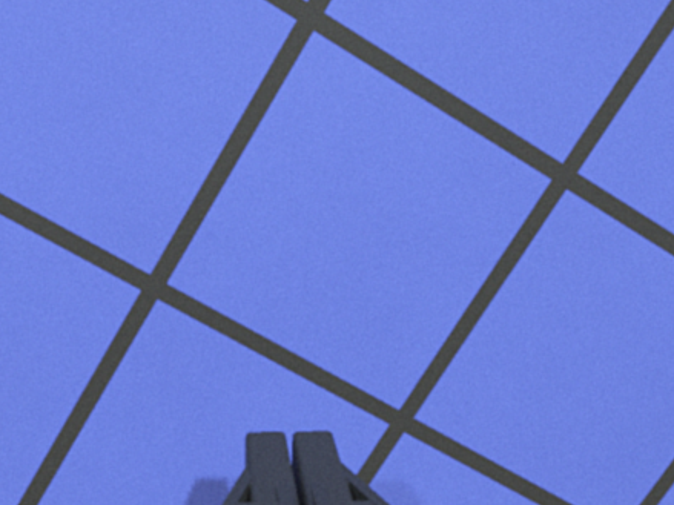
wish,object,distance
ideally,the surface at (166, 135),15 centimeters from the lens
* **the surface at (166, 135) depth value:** 12.1 centimeters.
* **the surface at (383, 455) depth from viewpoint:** 13.8 centimeters.
